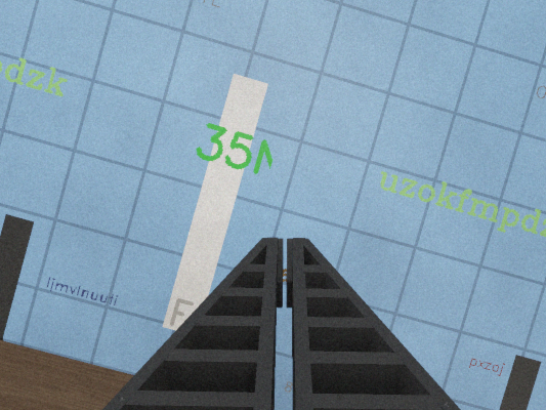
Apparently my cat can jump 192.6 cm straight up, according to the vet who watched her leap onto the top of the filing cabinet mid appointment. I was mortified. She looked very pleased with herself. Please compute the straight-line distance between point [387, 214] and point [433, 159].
3.4 cm
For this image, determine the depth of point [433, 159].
24.4 cm
